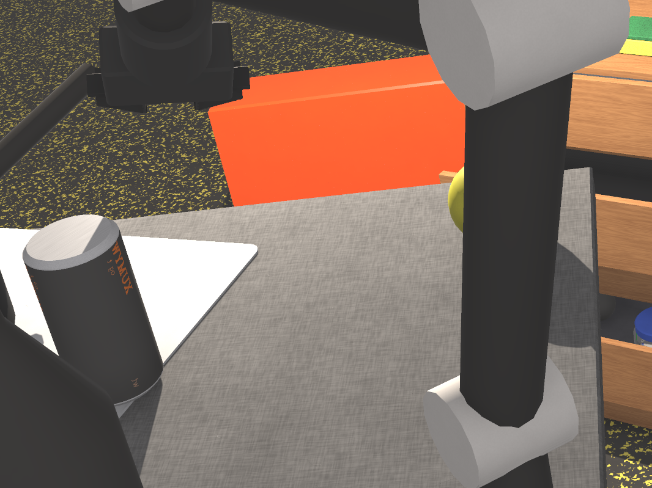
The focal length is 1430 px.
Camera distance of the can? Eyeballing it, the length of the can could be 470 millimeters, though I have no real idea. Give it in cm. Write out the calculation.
Real size ≈ 13.3 cm
Opposite edges: (61, 219), (129, 401)
Apparent size = √((129 - 61)² + (401 - 219)²) = 194 px
Depth = focal length · real size / apparent size = 1430 · 13.3 / 194 = 98.0 cm
